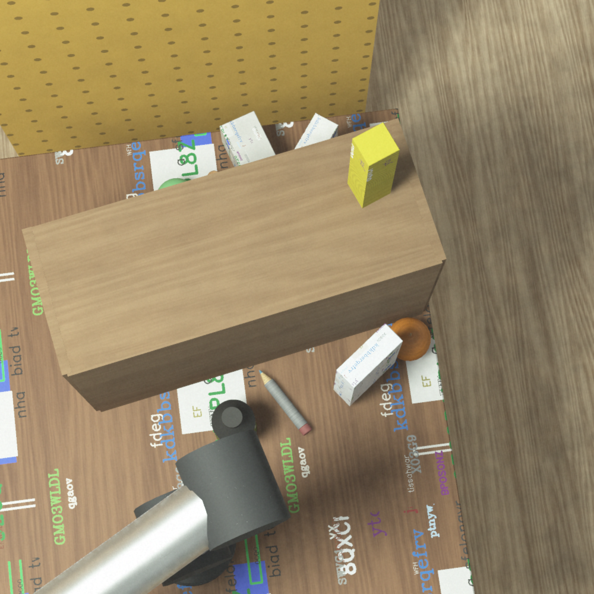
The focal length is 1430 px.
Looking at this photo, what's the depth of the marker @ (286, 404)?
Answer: 2.19 meters
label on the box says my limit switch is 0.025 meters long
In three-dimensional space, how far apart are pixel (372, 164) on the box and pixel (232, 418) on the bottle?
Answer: 0.49 meters
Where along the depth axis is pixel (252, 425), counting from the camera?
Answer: 2.1 meters
